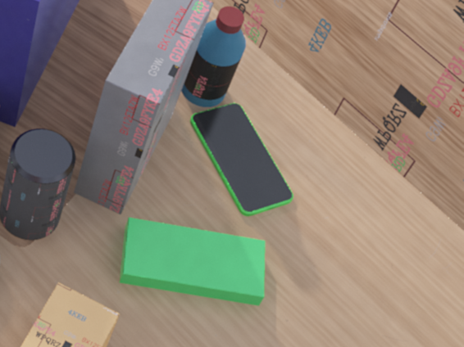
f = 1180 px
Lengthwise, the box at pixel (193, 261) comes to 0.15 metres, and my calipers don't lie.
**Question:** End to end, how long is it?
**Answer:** 0.15 metres

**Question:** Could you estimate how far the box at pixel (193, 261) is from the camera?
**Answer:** 1.22 metres

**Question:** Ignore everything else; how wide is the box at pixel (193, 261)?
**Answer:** 0.07 metres

